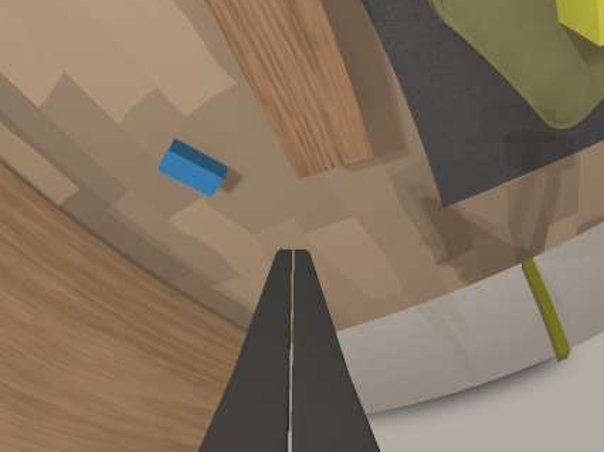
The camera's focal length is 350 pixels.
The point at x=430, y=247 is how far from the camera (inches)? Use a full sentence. Relative to the camera, the point at x=430, y=247 sits at a depth of 13.6 in.
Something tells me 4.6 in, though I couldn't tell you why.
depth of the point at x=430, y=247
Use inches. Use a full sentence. In camera coordinates, the point at x=430, y=247 has a depth of 13.6 in.
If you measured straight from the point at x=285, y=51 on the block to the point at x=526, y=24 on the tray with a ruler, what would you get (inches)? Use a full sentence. The straight-line distance between the point at x=285, y=51 on the block and the point at x=526, y=24 on the tray is 6.5 in.
